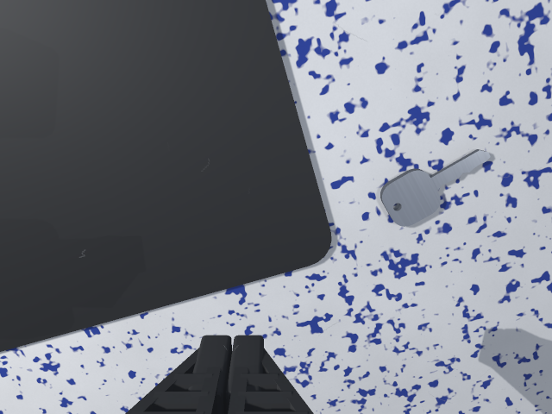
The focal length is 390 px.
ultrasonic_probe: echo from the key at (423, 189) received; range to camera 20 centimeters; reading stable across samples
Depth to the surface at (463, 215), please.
20.9 centimeters
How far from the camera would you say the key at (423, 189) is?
20 centimeters
